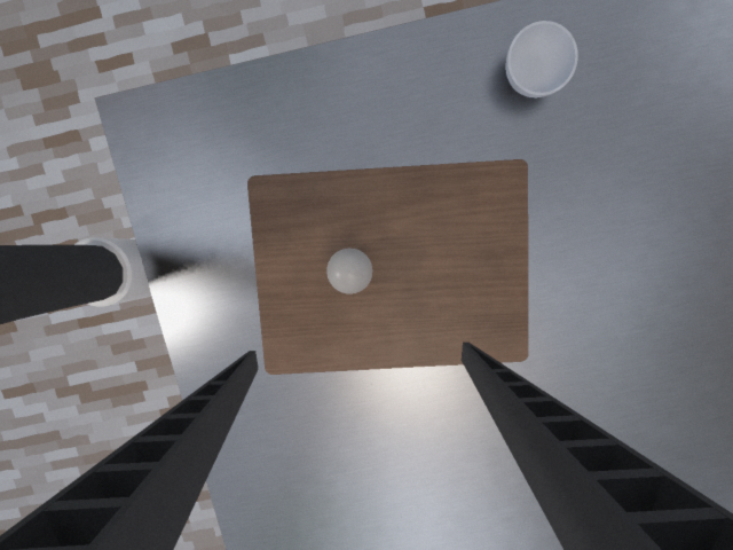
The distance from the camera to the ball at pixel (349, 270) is 311 millimeters.
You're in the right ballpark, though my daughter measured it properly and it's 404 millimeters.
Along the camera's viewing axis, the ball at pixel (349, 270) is 404 millimeters out.
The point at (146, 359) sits 1320 millimeters from the camera.
